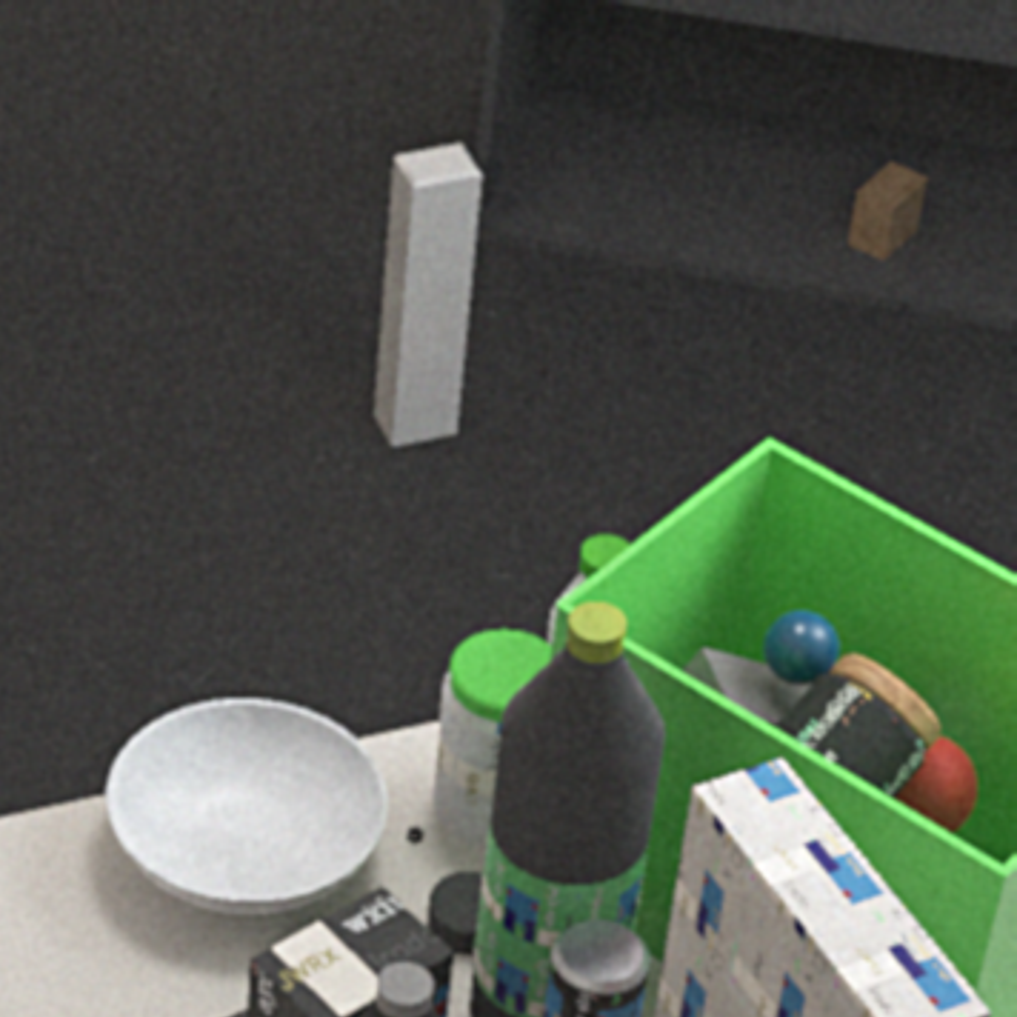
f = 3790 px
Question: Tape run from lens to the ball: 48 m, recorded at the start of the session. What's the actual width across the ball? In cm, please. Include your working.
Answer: 48 m can't be right, so I'll go by the picture.
Depth ~ 216.0 cm
Opposite edges: (774, 674), (825, 624)
Span in pixels = sqrt((825 - 774)**2 + (674 - 624)**2) = 71 px
True span = depth * span in pixels / focal length = 216.0 * 71 / 3790 = 4.0 cm
